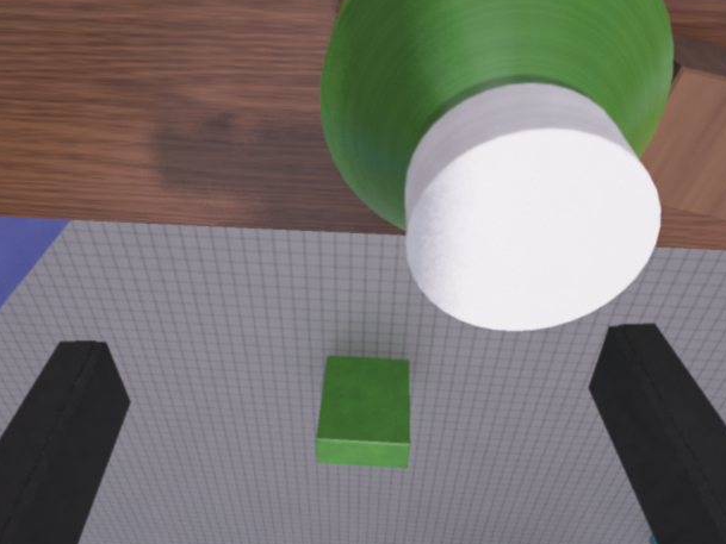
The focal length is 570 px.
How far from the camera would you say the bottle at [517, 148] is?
6.2 cm
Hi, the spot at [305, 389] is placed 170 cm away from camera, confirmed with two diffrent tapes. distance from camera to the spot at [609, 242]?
6.8 cm
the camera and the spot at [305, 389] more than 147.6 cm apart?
yep
